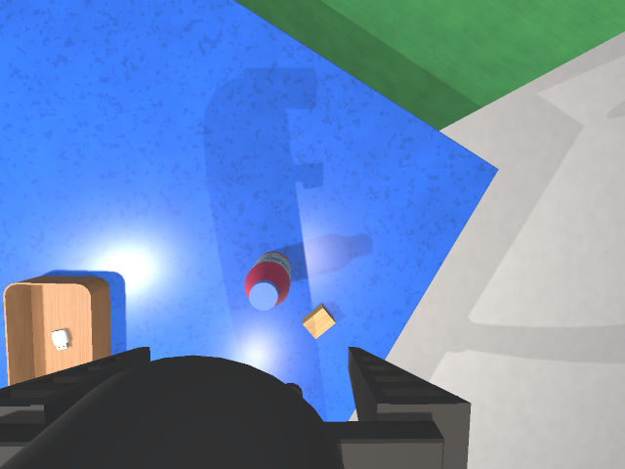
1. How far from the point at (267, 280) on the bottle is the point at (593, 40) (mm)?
Roughly 557mm.
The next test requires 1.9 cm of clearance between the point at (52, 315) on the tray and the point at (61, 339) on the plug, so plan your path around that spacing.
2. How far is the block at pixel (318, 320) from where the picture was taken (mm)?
436mm or so.
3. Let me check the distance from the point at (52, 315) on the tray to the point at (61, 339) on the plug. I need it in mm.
Approximately 39mm.
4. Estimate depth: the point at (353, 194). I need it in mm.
I'd estimate 444mm.
